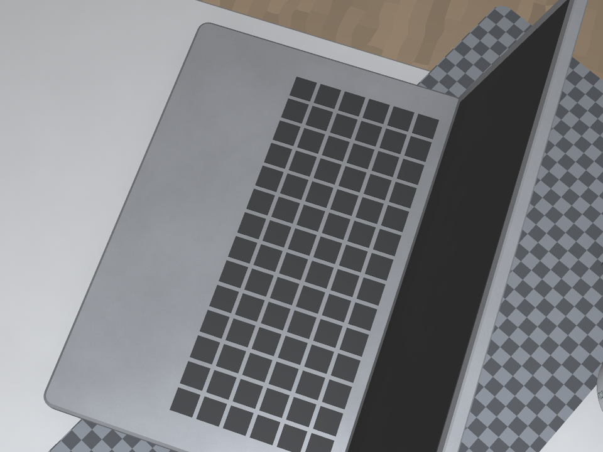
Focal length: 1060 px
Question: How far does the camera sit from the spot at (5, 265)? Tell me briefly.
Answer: Around 76.1 cm.

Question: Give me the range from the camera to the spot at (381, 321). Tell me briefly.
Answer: Maybe 73.3 cm.

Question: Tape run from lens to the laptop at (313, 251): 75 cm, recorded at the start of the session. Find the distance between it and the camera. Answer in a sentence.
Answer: It's 75 cm.

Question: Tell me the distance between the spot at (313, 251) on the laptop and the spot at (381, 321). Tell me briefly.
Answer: Straight line: 6.9 cm.

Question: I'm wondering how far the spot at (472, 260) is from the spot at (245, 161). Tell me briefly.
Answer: Straight line: 23.1 cm.

